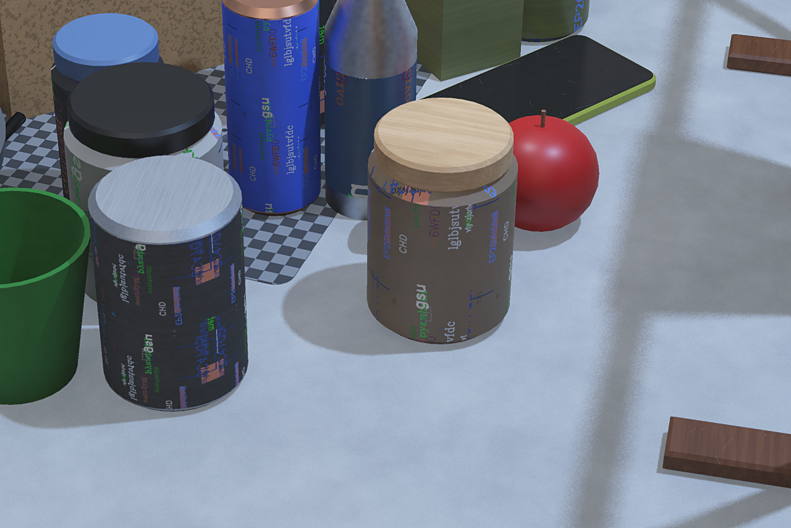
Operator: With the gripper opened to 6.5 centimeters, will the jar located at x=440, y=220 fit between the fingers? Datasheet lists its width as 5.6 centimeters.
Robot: yep
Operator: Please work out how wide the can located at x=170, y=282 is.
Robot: ~5.4 centimeters
